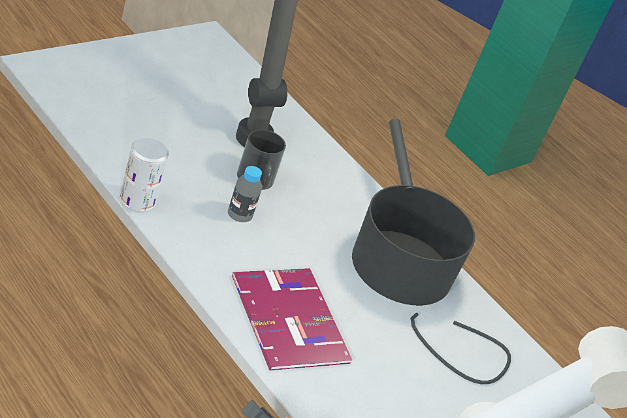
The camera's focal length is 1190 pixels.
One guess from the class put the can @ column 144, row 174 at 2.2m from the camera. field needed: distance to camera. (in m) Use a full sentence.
The depth of the can @ column 144, row 174 is 2.1m.
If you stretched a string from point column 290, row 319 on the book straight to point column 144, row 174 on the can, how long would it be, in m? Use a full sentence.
In the real scene, point column 290, row 319 on the book and point column 144, row 174 on the can are separated by 0.4m, point to point.
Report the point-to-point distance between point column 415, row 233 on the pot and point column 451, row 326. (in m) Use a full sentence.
Going straight from point column 415, row 233 on the pot to point column 451, row 326 covers 0.2m.
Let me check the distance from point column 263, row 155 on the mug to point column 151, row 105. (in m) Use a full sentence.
A string stretched from point column 263, row 155 on the mug to point column 151, row 105 would measure 0.3m.
